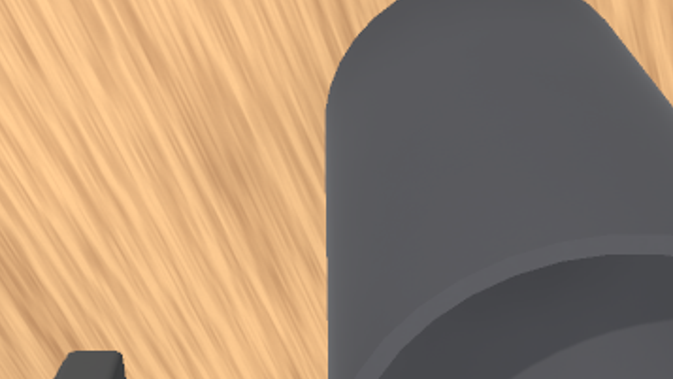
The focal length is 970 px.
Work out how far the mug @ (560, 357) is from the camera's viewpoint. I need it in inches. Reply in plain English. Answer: The camera depth at the mug @ (560, 357) is 8.4 inches.
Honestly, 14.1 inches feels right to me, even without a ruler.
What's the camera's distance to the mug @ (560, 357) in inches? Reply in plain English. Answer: Measured from the camera, the mug @ (560, 357) is 8.4 inches away.
